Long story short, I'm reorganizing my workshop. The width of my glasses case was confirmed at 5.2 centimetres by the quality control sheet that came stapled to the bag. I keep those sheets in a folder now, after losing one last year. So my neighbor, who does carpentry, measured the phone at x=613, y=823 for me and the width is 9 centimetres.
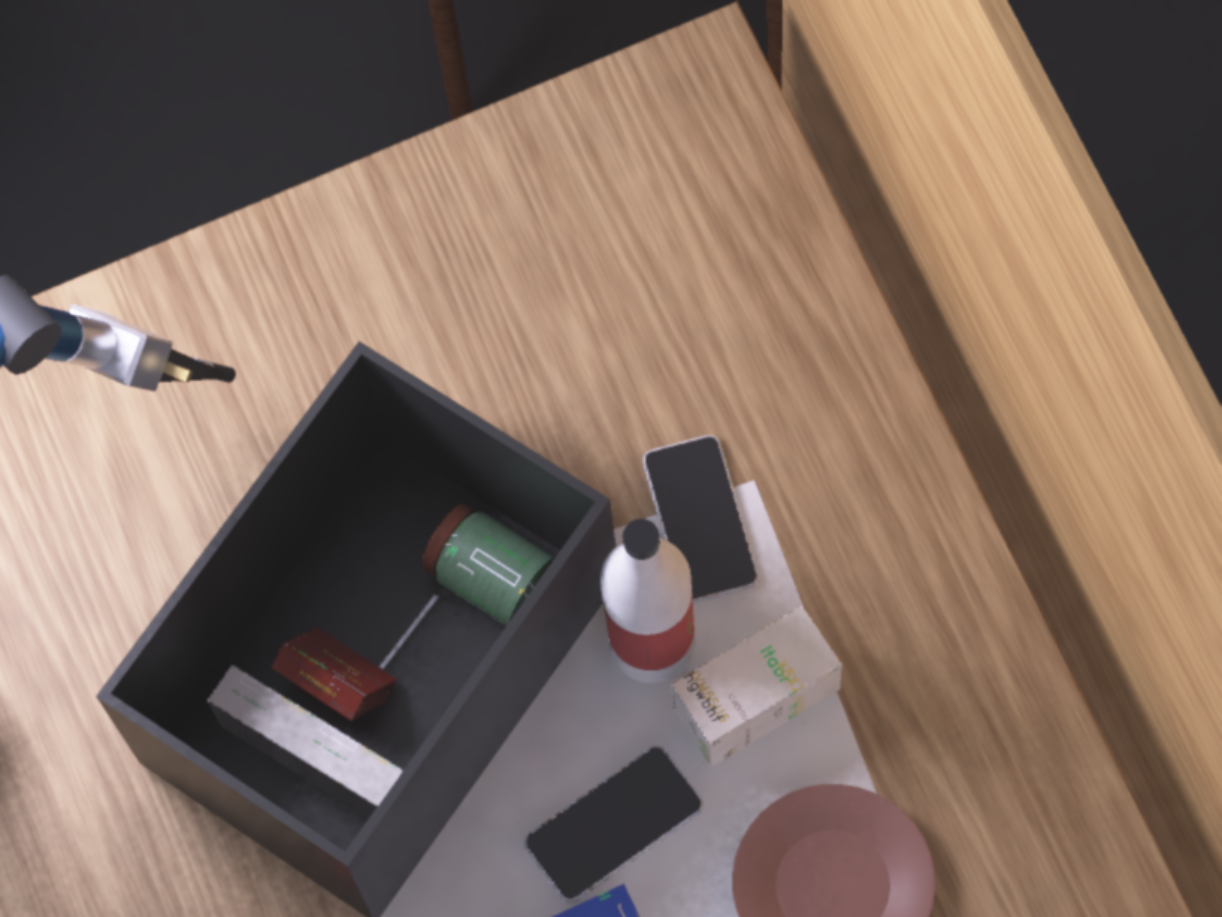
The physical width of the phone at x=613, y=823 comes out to 9 centimetres.
